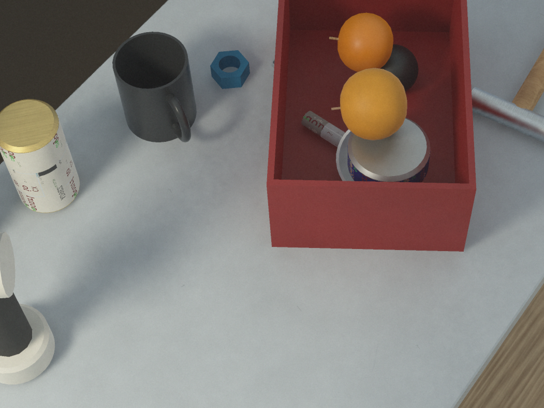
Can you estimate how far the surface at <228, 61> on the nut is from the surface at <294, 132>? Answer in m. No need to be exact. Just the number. 0.12
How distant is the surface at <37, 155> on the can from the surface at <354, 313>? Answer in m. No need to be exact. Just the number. 0.35
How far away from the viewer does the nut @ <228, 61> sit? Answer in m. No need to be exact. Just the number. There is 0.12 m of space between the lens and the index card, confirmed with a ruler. 1.32
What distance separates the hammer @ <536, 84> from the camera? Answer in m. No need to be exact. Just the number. 1.26
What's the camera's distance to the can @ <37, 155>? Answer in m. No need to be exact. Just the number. 1.13
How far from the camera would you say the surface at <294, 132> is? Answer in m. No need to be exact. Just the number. 1.27
